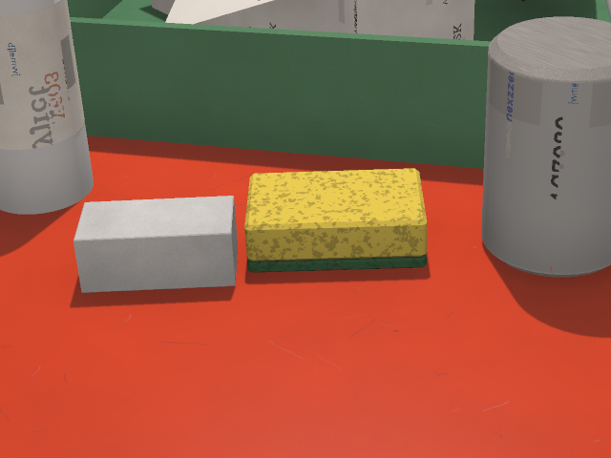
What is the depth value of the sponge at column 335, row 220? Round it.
Roughly 0.59 m.
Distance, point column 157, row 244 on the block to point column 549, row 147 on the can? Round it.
Roughly 0.19 m.
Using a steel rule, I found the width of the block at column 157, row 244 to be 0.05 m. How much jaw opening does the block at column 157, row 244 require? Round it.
0.05 m.
